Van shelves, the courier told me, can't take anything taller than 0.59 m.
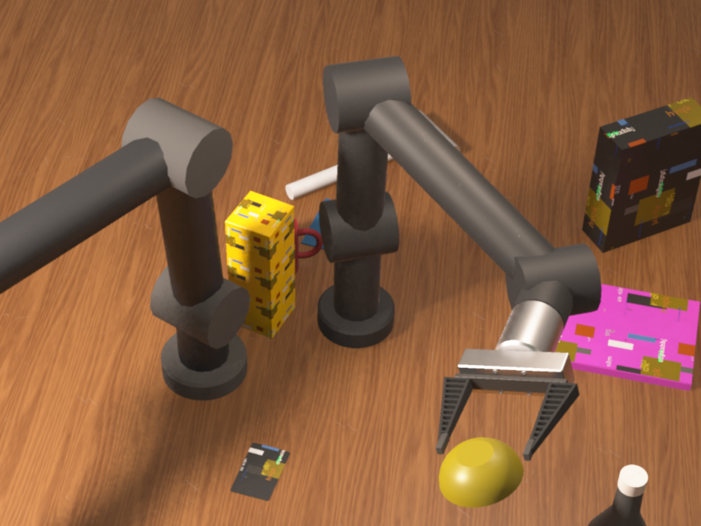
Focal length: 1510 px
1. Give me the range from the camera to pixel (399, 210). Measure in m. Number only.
2.38
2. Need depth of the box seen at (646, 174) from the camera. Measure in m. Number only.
2.24
